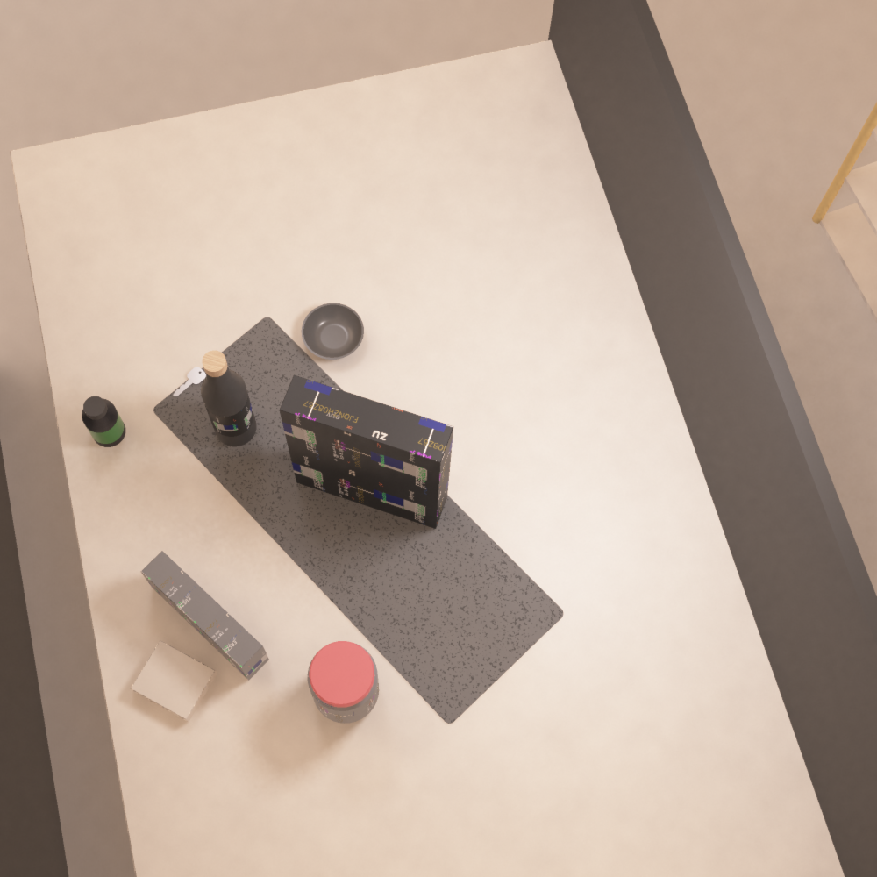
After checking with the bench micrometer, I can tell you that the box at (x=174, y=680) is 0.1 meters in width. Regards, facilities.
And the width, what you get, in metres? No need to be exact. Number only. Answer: 0.1
